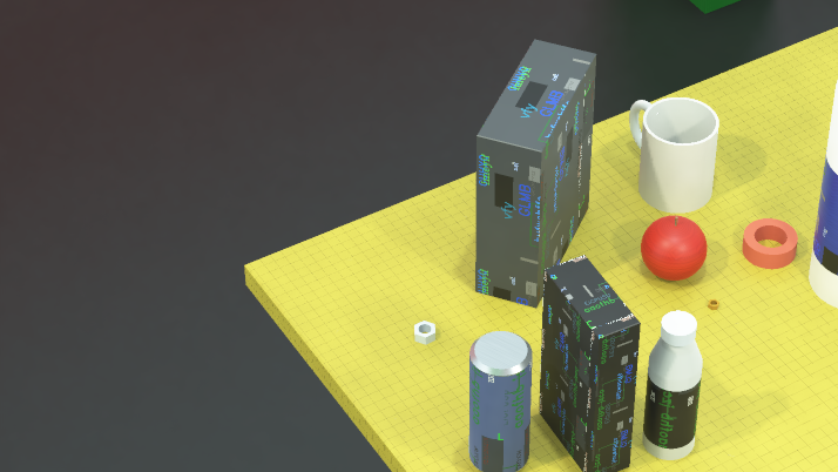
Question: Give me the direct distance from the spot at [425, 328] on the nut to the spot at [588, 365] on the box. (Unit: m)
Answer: 0.26

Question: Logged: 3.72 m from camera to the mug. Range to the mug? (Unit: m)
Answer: 3.72

